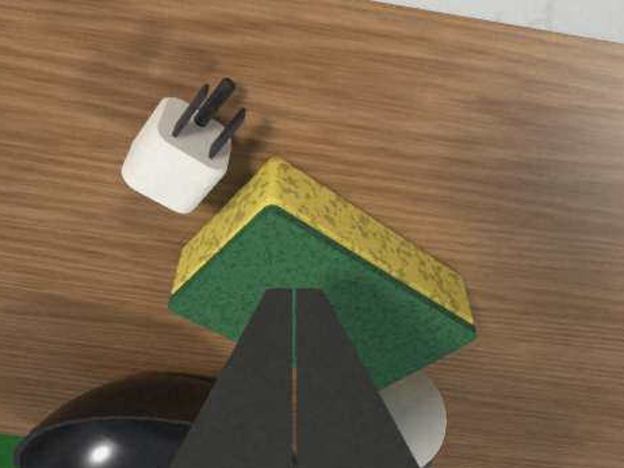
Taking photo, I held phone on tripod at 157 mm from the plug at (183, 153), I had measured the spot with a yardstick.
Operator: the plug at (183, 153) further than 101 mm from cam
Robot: yep
